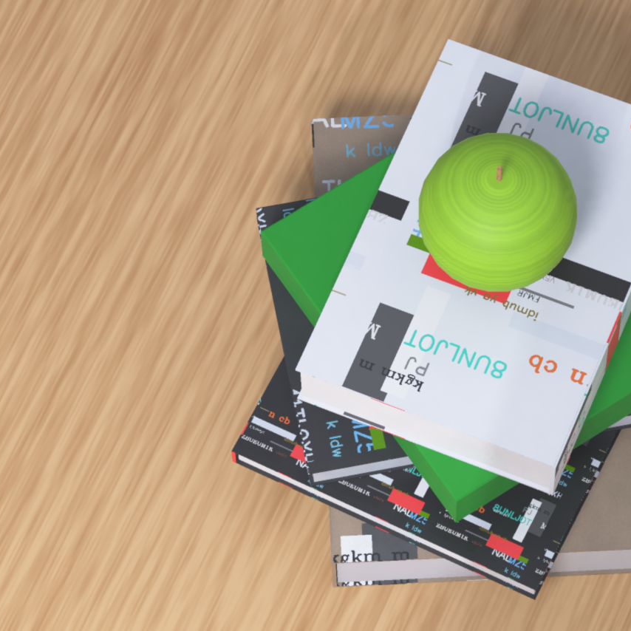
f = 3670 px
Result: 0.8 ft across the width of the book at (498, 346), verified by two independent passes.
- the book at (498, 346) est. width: 0.8 ft
